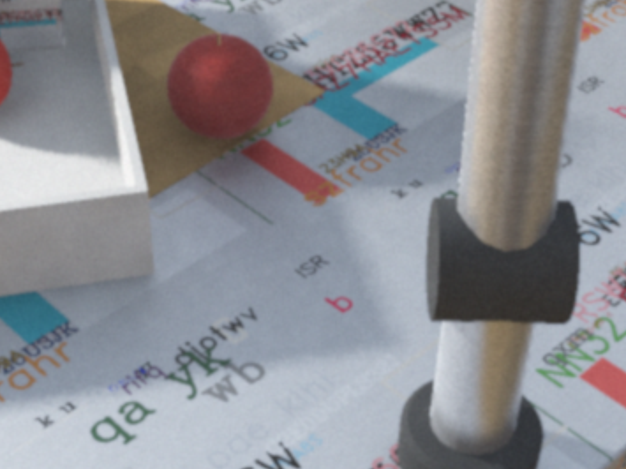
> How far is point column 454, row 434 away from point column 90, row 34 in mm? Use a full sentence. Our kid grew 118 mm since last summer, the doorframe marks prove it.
In the real scene, point column 454, row 434 and point column 90, row 34 are separated by 556 mm, point to point.
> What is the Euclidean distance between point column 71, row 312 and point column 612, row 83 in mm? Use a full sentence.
The Euclidean distance from point column 71, row 312 to point column 612, row 83 measures 503 mm.
